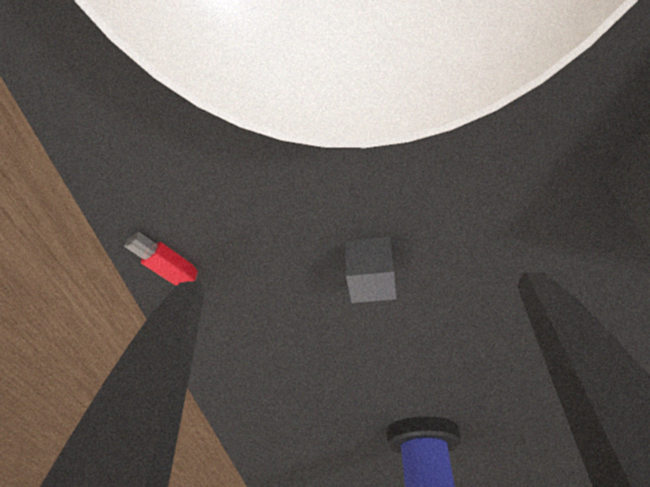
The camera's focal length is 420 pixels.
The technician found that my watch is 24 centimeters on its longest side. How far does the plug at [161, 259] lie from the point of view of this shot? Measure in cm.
27.2 centimetres.

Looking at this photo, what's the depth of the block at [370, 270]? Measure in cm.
25.5 centimetres.

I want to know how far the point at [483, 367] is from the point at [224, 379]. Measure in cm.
26 centimetres.

